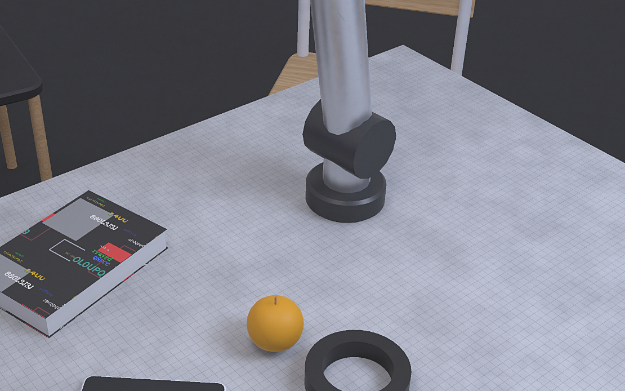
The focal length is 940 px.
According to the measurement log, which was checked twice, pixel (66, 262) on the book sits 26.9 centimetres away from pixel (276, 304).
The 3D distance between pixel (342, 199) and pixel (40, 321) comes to 40.9 centimetres.
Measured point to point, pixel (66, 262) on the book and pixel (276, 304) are 26.9 centimetres apart.
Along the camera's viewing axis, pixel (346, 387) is 101.2 centimetres out.
